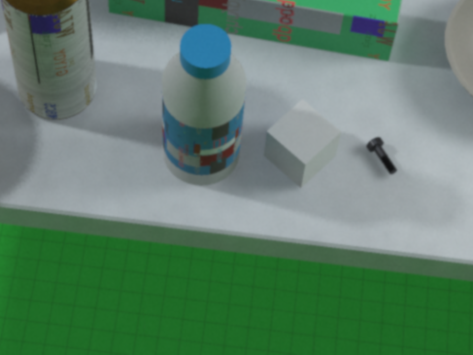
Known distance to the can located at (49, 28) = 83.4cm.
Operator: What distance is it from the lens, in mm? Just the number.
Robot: 834
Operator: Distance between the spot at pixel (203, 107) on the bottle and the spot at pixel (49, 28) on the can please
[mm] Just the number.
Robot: 103
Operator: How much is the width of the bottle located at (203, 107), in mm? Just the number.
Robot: 50
